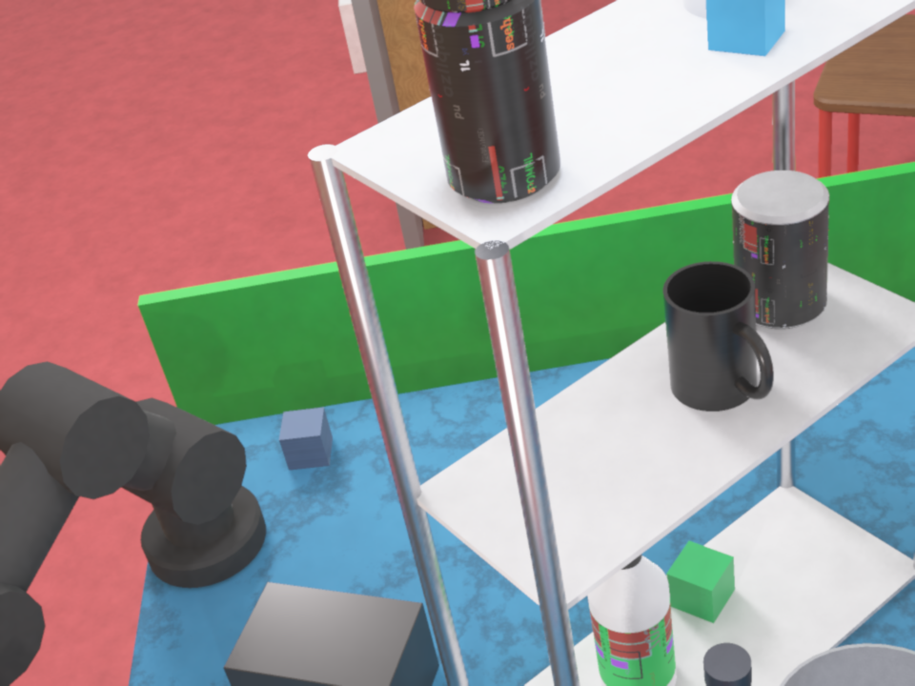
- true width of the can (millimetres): 72
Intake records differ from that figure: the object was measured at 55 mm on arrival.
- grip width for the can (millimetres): 55
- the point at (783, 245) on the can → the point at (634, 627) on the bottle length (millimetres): 257
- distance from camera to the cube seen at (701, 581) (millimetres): 915
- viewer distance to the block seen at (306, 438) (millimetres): 1108
